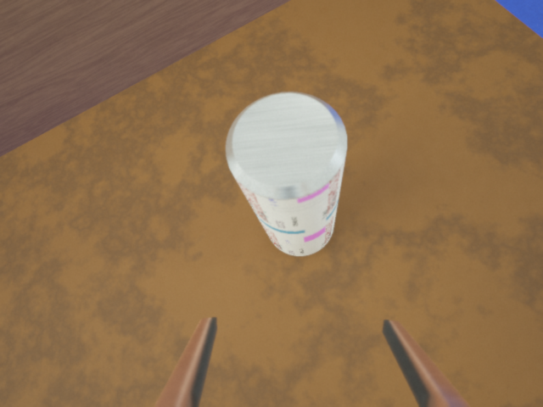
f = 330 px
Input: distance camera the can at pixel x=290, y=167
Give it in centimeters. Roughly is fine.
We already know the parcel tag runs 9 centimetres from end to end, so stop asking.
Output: 13
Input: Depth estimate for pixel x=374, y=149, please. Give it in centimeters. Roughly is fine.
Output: 28
